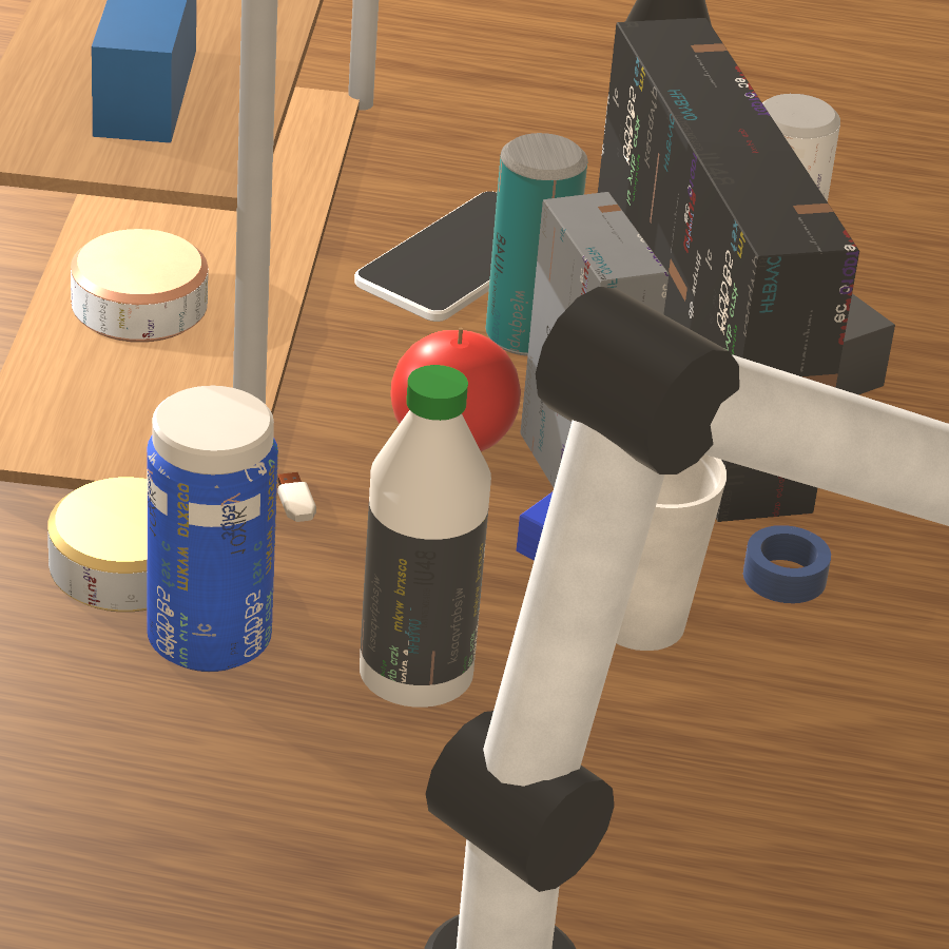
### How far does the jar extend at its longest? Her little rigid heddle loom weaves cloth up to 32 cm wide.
15 cm

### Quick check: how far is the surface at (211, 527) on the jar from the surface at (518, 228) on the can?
37 cm

